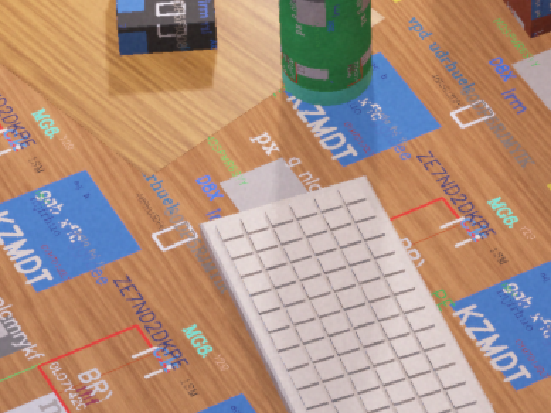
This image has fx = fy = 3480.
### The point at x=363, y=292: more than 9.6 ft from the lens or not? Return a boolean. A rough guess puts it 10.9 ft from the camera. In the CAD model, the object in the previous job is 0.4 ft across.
false

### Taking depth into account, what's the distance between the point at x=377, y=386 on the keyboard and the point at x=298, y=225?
0.5 ft

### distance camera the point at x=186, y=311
8.2 ft

